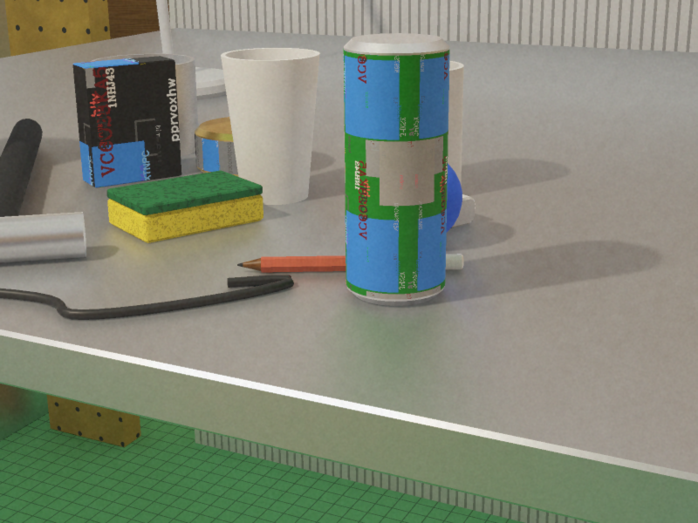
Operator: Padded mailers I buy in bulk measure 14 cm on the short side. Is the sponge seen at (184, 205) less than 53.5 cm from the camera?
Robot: No.
